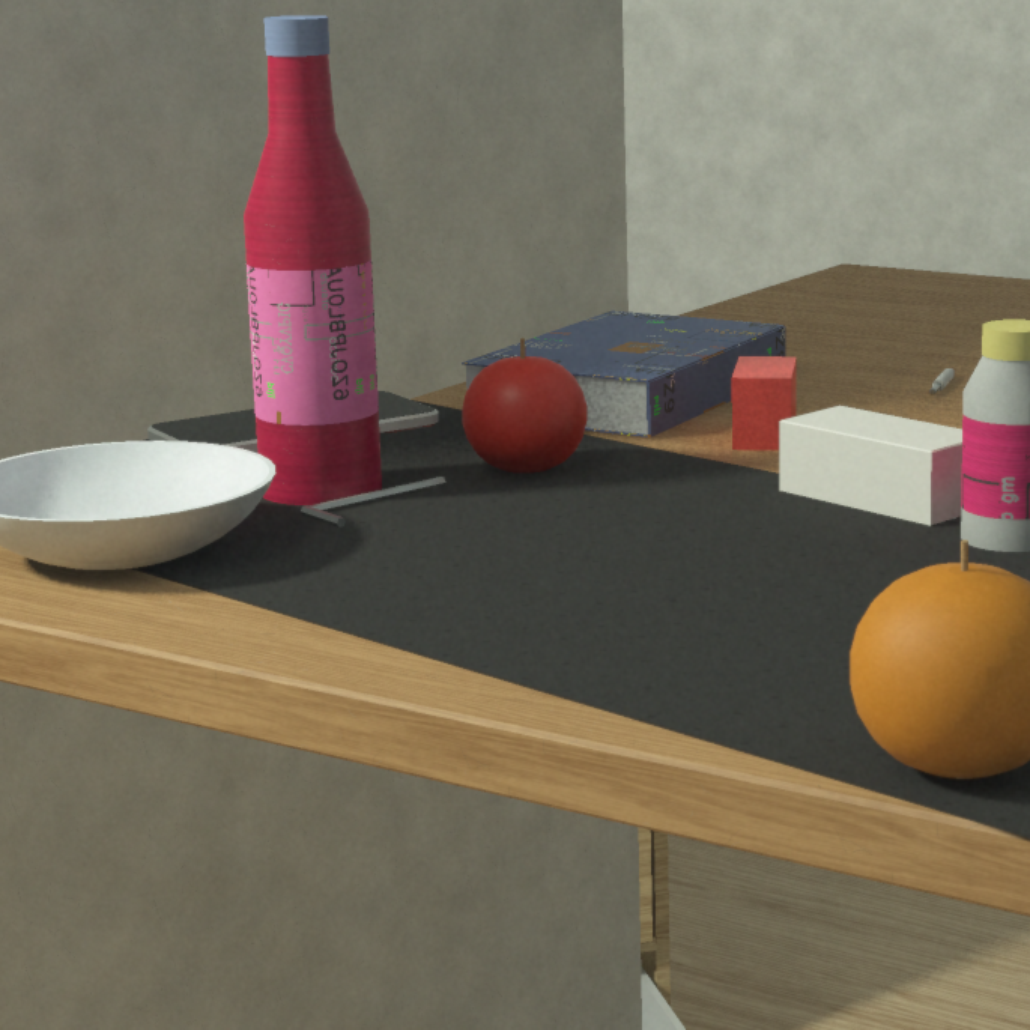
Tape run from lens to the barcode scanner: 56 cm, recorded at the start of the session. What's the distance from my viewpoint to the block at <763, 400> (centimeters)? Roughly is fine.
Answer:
~126 cm
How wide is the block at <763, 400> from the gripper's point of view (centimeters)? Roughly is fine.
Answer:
~3 cm
